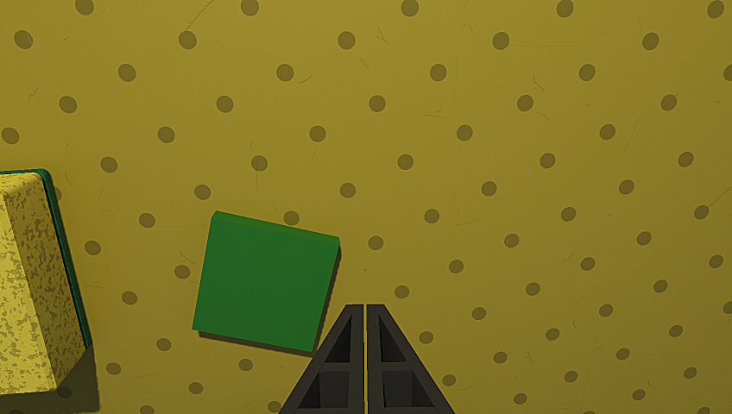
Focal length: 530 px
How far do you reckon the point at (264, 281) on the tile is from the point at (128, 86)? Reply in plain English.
I get 10.4 centimeters.
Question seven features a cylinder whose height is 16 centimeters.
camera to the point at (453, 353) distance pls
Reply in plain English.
It's 27.5 centimeters away.
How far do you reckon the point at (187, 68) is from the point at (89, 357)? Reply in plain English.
About 15.4 centimeters apart.
